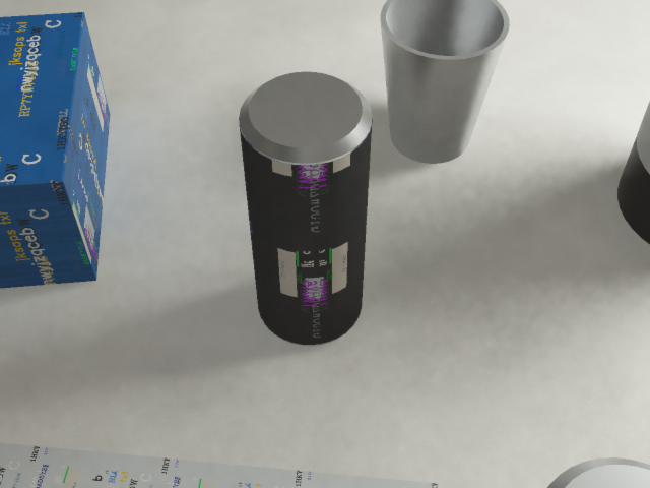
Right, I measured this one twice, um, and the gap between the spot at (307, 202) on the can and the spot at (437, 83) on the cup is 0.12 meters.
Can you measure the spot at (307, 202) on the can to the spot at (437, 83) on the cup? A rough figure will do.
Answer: 0.12 meters
